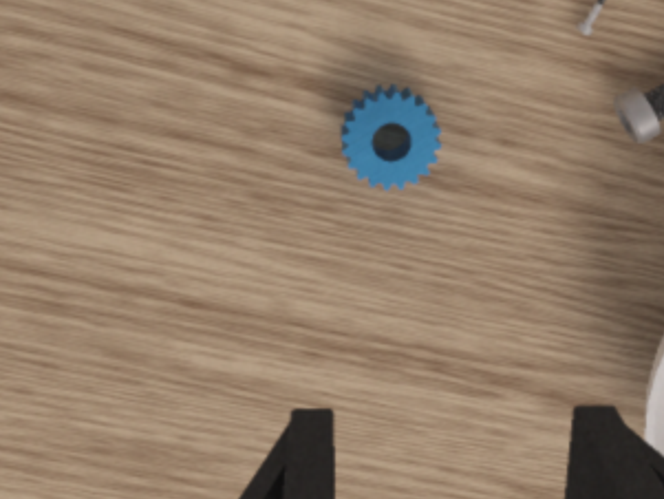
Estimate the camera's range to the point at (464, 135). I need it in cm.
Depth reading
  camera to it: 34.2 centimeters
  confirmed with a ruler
34.2
